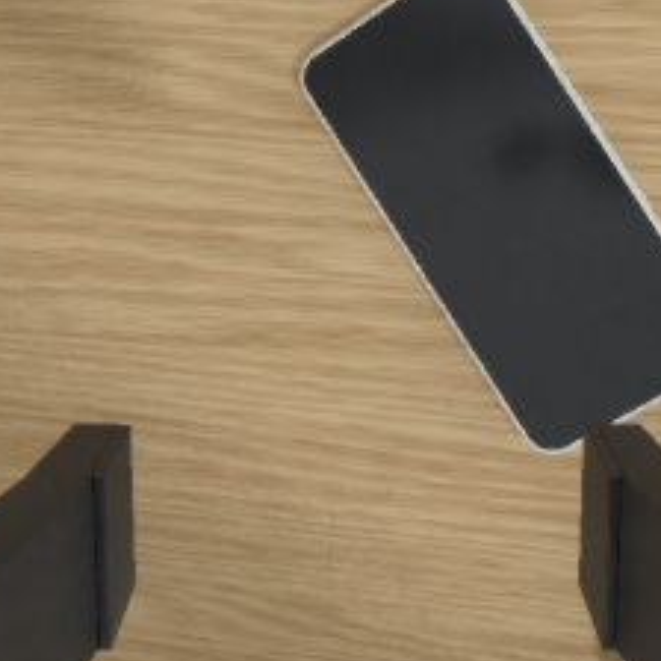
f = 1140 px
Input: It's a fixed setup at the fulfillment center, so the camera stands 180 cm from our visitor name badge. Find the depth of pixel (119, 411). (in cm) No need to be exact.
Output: 44
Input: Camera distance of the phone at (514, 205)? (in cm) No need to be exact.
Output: 37
